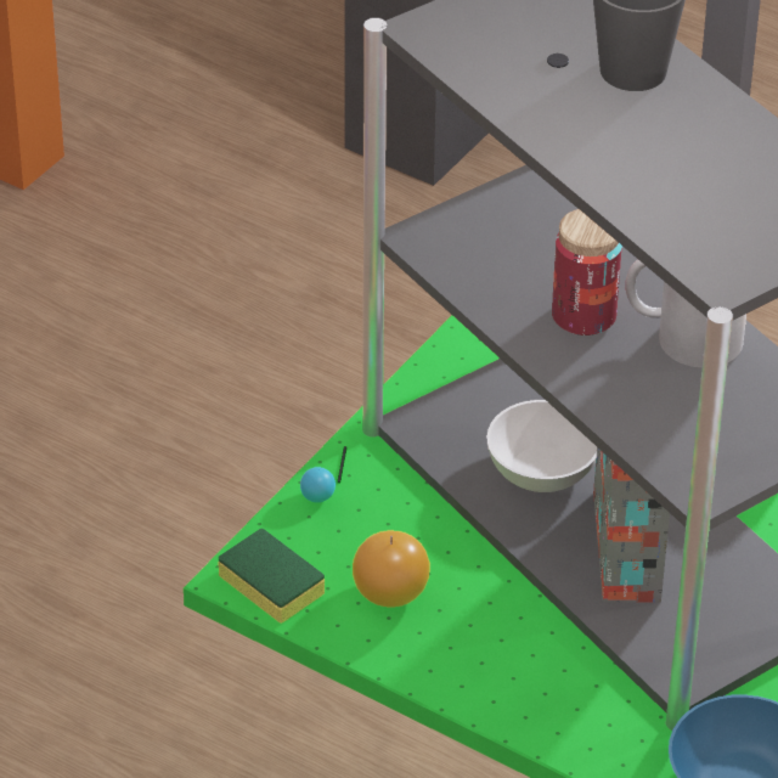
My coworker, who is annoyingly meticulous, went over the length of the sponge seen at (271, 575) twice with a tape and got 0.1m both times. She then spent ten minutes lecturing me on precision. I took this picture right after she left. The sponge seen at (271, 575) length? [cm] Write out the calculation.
Actual size ≈ 10.0 cm (from the question)
There's nothing to calculate: the length is 10.0 cm.
